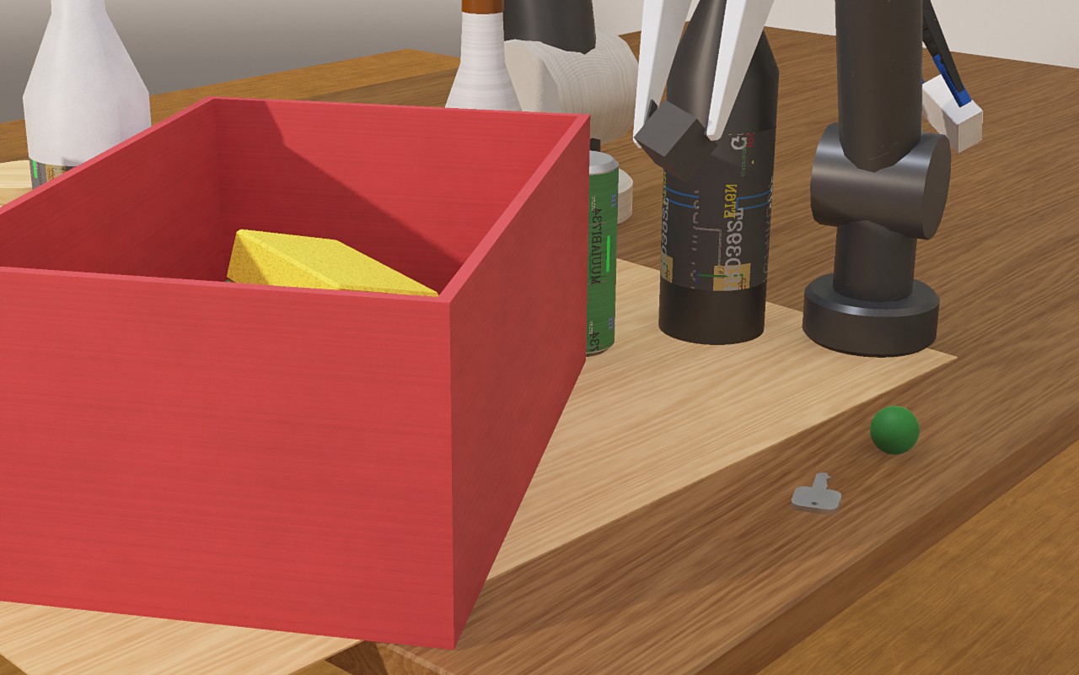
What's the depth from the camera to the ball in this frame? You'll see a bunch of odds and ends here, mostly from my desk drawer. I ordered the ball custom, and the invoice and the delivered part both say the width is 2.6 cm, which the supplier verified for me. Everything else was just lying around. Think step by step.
Actual size = 2.6 cm, as given
Opposite edges: (870, 430), (919, 430)
Size in pixels = 919 - 870 = 49 px
Focal length ≈ 1620 px
Depth = focal length × actual size / size in pixels = 1620 × 2.6 / 49 = 86.0 cm
